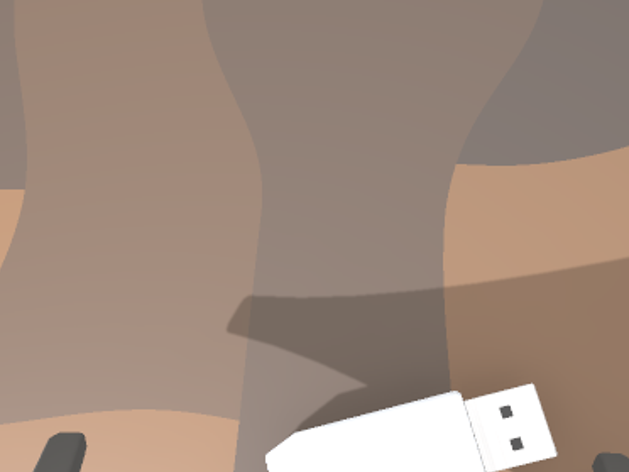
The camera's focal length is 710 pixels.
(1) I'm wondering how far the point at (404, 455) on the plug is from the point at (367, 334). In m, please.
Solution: 0.023
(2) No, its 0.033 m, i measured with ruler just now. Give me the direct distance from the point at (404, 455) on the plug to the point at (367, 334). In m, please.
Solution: 0.033
